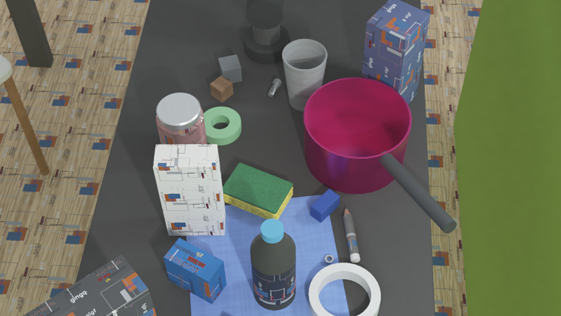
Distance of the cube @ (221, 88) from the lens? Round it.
1.39 m or so.
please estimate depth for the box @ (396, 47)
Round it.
1.25 m, roughly.
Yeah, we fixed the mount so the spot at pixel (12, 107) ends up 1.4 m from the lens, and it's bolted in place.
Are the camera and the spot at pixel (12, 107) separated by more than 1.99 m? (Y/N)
N
